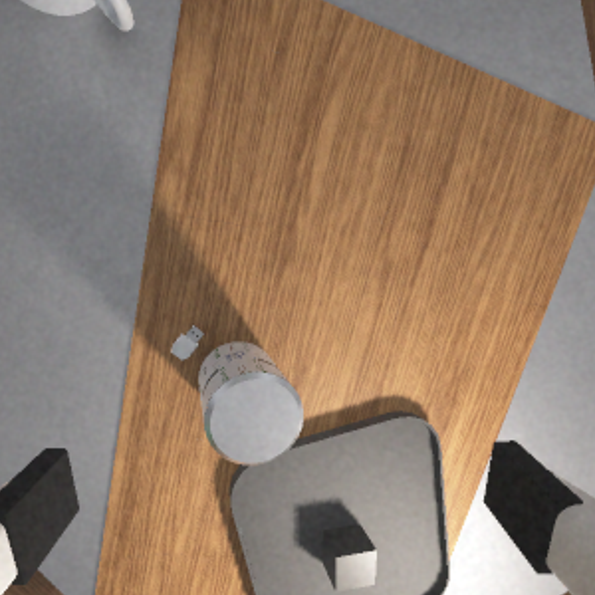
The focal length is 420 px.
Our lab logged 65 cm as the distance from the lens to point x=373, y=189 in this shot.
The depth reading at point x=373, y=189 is 65 cm.
